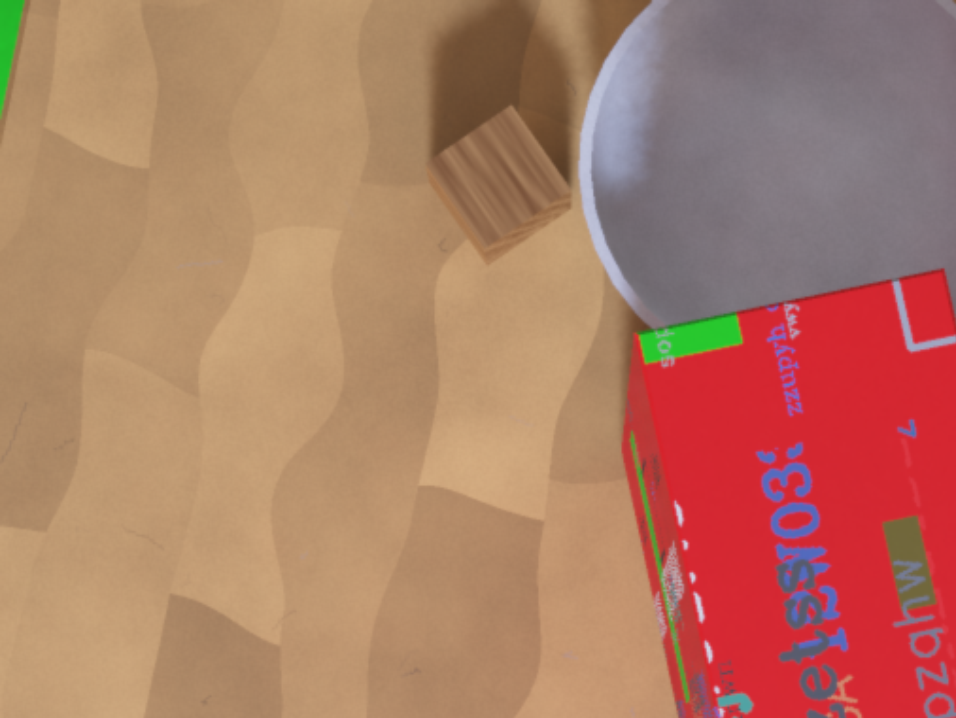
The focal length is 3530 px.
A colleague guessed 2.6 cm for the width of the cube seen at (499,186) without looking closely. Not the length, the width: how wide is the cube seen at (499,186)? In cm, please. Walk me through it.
Distance from the camera ≈ 90.3 cm
Edge pixels: (454, 216), (544, 153)
Span in pixels = √((544 - 454)² + (216 - 153)²) = 110 px
Real span = distance from the camera × span in pixels / focal length = 90.3 × 110 / 3530 = 2.8 cm
